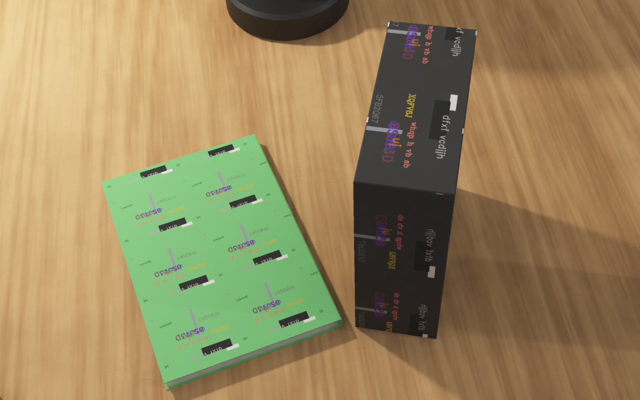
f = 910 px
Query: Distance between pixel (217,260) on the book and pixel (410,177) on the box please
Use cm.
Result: I get 23.7 cm.
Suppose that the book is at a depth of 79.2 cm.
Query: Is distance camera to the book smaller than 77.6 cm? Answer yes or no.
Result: No
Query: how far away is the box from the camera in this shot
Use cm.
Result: The depth is 60.7 cm.
